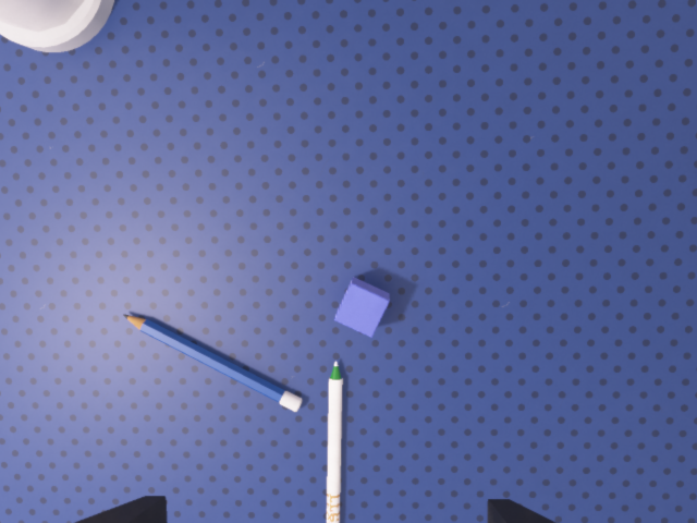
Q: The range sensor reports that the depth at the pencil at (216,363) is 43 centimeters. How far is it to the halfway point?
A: It works out to 21.5 centimeters.
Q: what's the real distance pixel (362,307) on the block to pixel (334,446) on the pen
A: Straight line: 10.6 centimeters.
